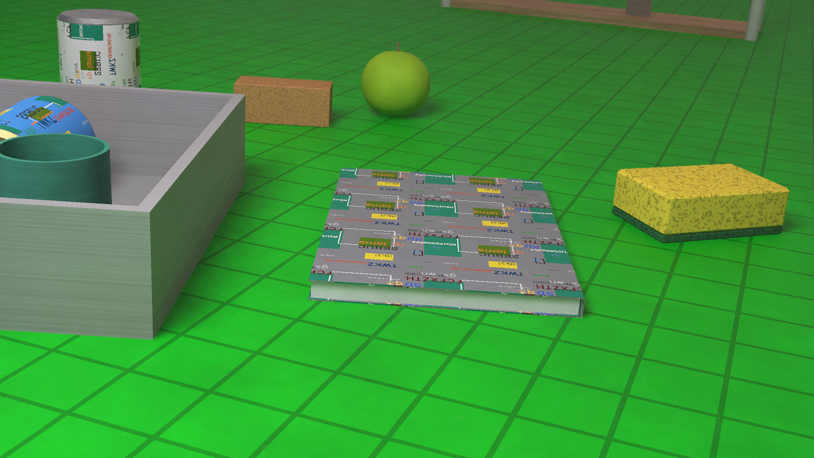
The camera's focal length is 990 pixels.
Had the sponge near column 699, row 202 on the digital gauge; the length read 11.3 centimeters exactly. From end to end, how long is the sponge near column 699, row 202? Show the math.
Physical size = 11.3 cm (your figure)
So the length is 11.3 cm.
